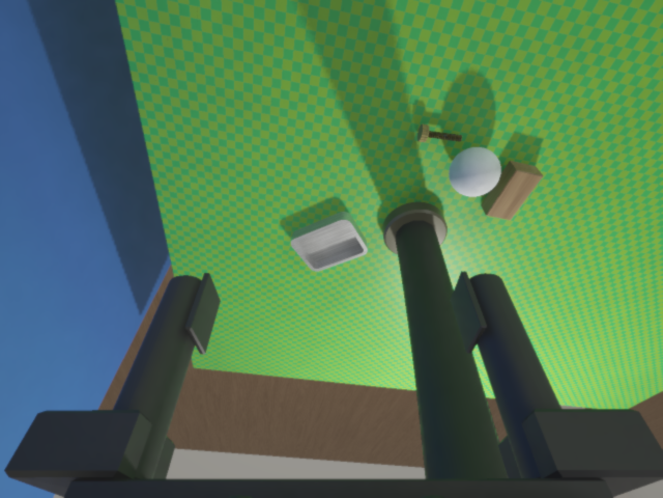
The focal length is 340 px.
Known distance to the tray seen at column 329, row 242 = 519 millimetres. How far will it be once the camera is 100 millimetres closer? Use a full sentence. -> That comes to 419 millimetres.
